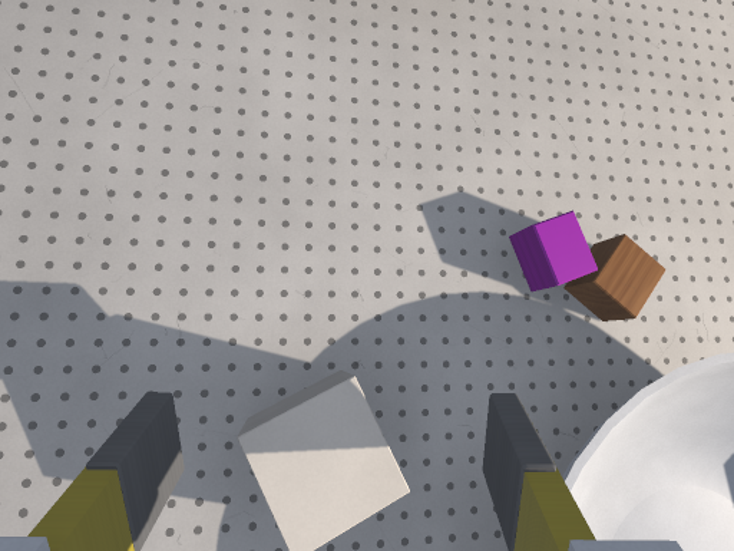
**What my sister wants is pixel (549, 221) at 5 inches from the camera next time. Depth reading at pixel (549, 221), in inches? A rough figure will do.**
7 inches

